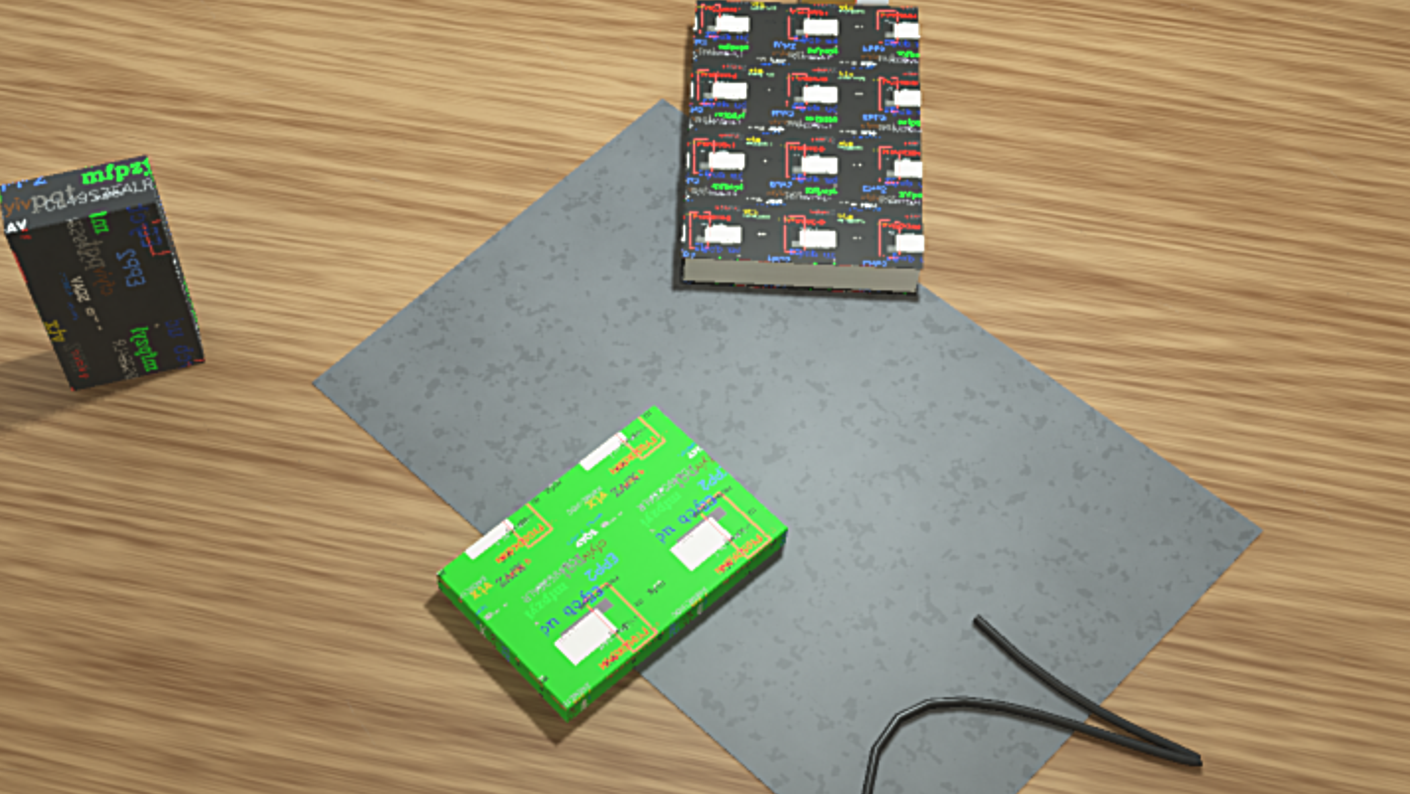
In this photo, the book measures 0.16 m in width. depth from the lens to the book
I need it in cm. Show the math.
True size = 16.0 cm, as given
Opposite edges: (689, 140), (919, 151)
Apparent size = sqrt((919 - 689)**2 + (151 - 140)**2) = 230 px
Focal length ~ 1910 px
Depth = focal length * true size / apparent size = 1910 * 16.0 / 230 = 132.9 cm
